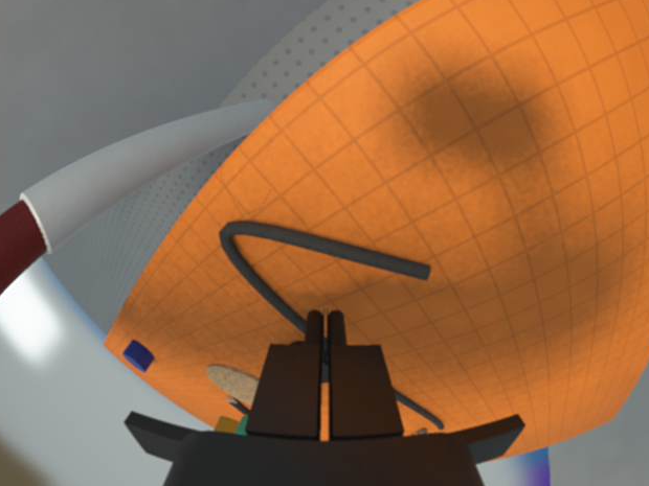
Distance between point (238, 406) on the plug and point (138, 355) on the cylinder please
about 6 inches
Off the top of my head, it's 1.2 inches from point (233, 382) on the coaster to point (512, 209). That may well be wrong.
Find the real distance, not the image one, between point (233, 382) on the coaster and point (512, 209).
about 10.9 inches
